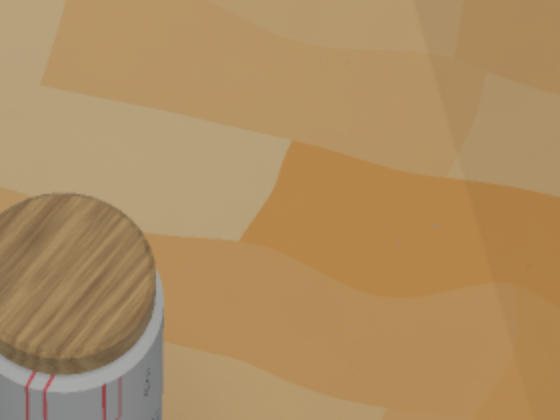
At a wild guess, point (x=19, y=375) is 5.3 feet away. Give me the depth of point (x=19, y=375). about 5.6 feet
